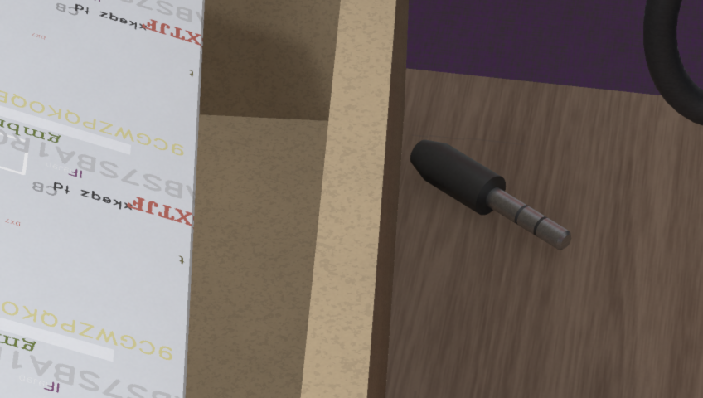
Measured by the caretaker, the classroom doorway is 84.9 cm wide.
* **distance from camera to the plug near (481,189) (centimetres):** 85.7
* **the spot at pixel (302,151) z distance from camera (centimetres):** 88.4
